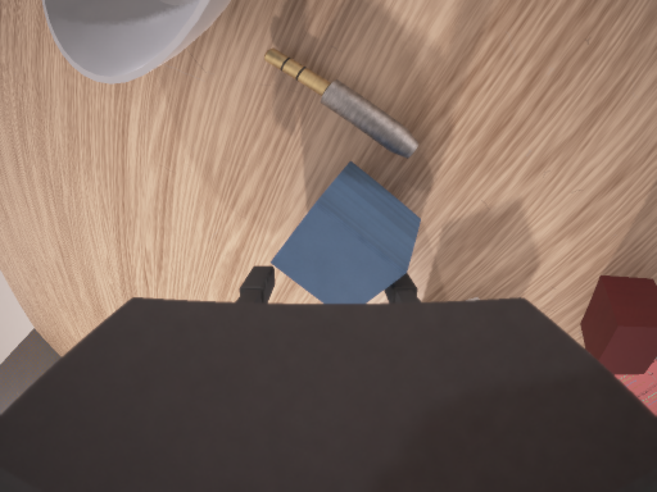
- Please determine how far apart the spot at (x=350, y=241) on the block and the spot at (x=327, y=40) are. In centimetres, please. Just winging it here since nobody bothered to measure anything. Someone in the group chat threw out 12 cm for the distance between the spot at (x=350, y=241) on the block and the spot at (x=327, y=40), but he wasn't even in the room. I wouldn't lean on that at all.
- About 8 cm
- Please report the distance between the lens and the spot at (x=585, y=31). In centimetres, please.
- About 7 cm
